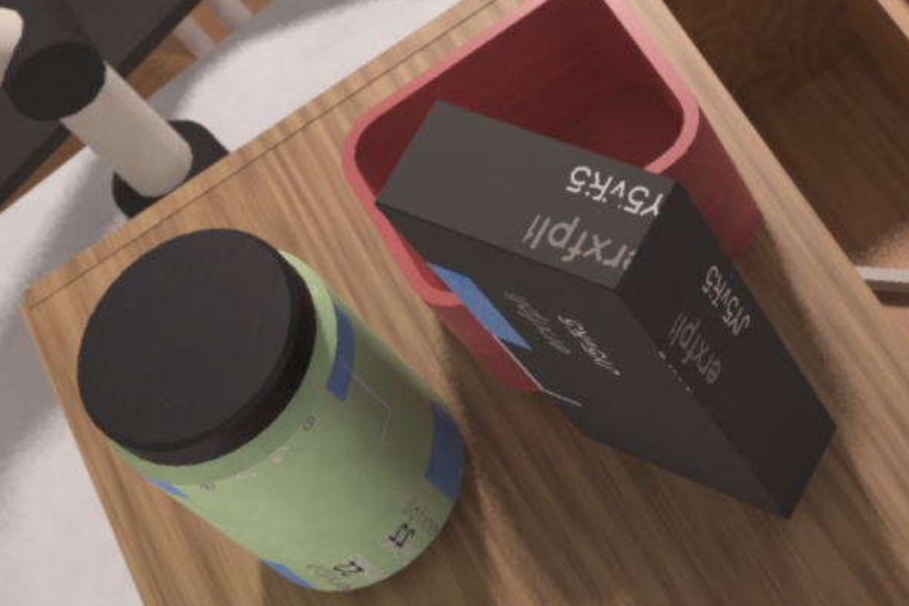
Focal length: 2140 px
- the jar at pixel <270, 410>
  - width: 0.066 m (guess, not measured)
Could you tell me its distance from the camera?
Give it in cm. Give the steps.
Real span ≈ 8.0 cm
Edge pixels: (197, 515), (348, 304)
Span in the image = √((348 − 197)² + (515 − 304)²) = 259 px
Depth = focal length × real span / span in the image = 2140 × 8.0 / 259 = 66.1 cm
